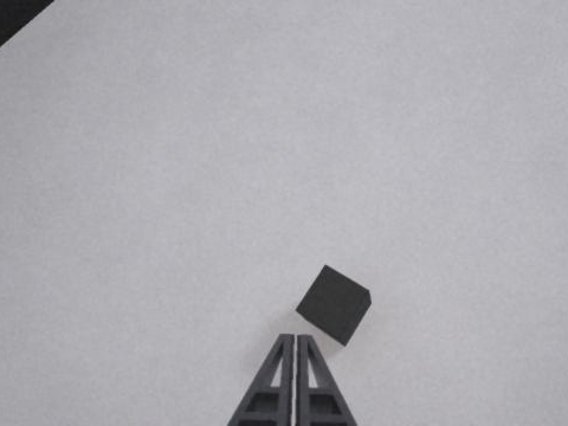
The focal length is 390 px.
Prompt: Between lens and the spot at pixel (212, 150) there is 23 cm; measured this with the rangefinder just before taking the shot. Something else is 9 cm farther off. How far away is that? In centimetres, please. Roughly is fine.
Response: 32

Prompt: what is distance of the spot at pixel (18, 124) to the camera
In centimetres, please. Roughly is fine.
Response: 28

